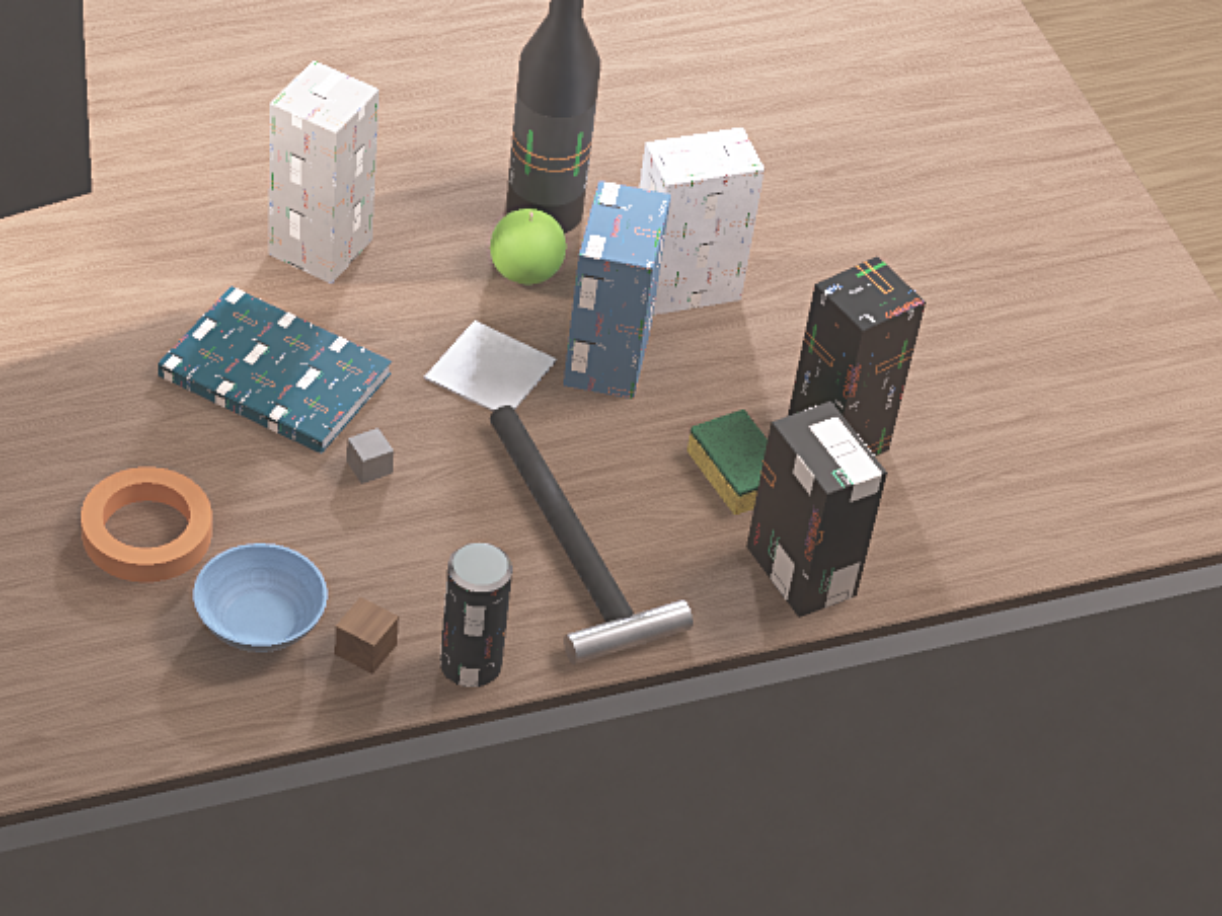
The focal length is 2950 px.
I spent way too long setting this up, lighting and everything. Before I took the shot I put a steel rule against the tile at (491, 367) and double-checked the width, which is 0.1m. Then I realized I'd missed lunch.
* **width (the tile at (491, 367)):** 0.1m
